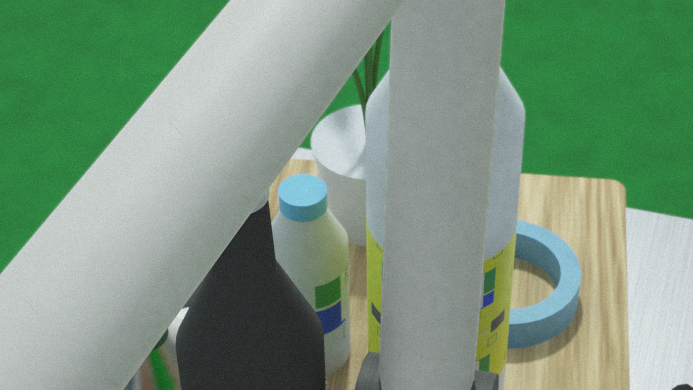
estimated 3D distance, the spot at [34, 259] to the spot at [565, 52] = 210.7 cm.
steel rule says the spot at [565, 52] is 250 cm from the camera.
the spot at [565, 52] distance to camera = 250 cm.
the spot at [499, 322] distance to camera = 91.8 cm.
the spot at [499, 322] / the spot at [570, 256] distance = 15.9 cm.
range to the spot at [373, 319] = 92.9 cm.
